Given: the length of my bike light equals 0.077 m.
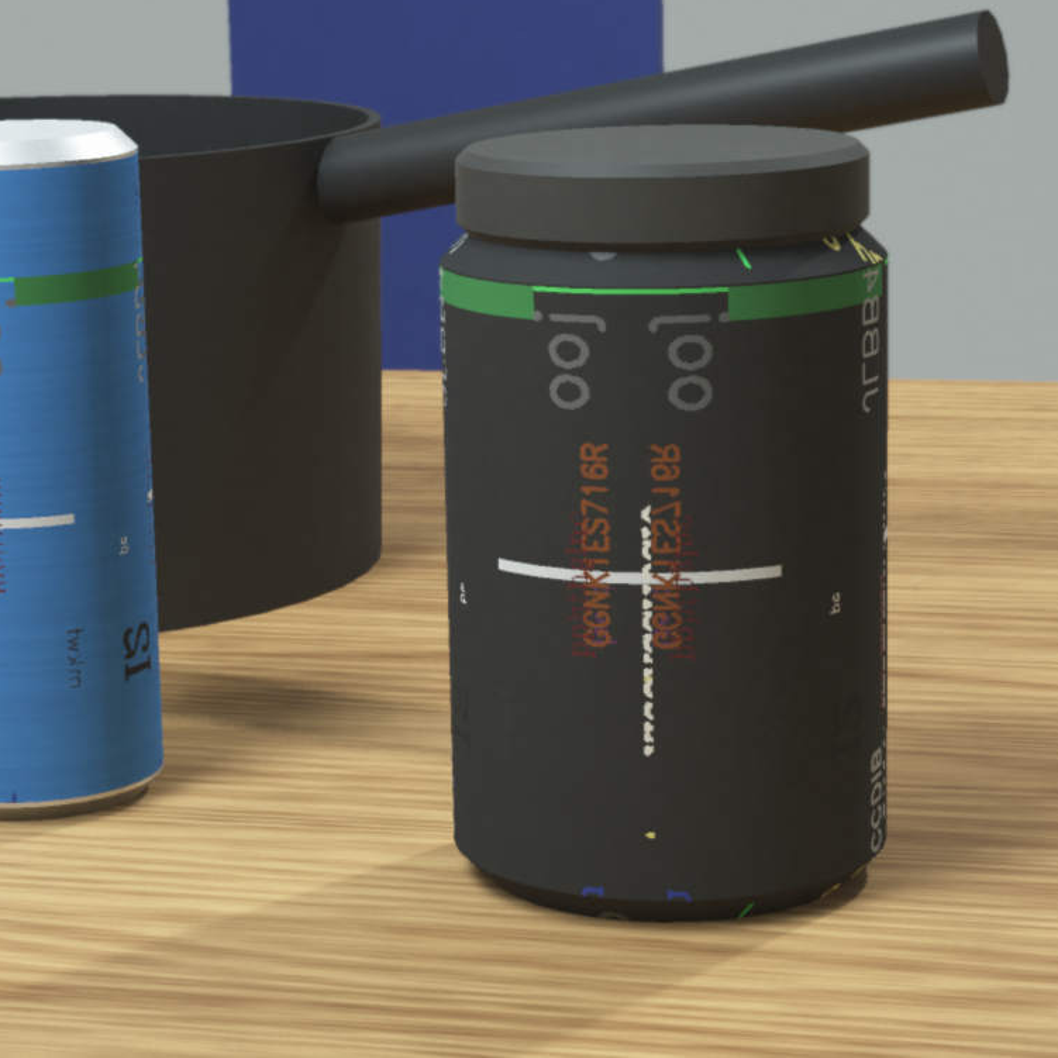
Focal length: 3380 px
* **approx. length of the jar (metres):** 0.143
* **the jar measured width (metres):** 0.078
